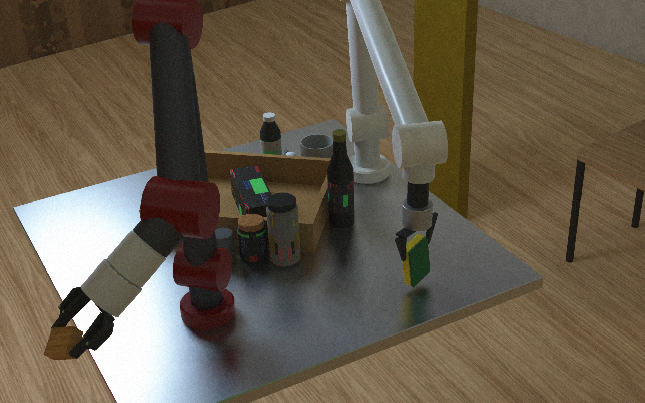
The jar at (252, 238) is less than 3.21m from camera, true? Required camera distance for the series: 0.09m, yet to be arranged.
yes

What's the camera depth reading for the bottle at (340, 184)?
2.13m

